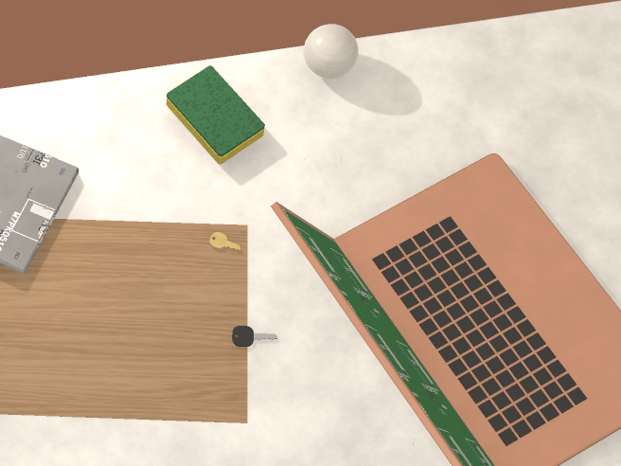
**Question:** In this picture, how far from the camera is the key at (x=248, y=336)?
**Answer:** 2.04 meters

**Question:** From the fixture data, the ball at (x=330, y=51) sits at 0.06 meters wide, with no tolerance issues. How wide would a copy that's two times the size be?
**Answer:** 0.12 meters

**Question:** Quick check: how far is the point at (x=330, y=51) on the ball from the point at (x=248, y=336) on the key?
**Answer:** 0.34 meters

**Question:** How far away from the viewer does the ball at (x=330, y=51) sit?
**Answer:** 1.98 meters

